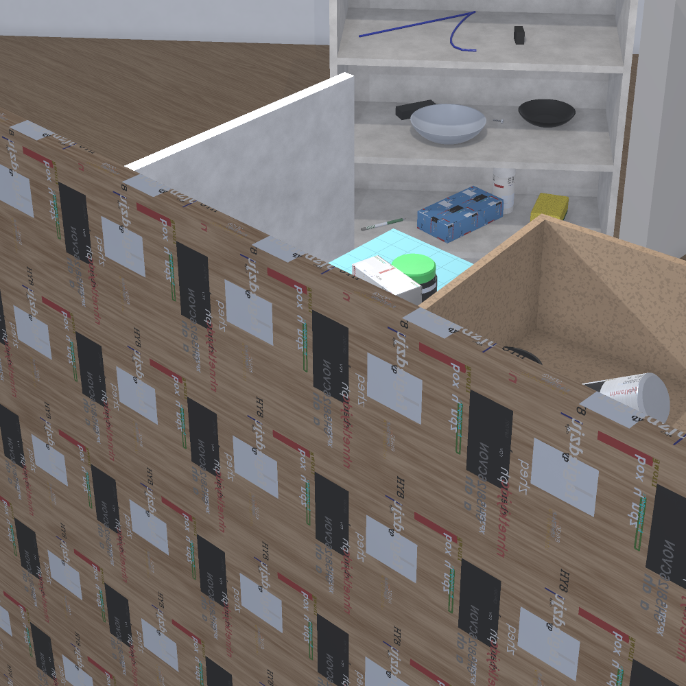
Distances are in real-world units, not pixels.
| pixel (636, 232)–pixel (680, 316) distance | 2.01 meters |
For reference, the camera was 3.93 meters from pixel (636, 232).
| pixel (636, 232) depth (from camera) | 3.93 meters |
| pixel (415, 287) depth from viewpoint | 1.87 meters |
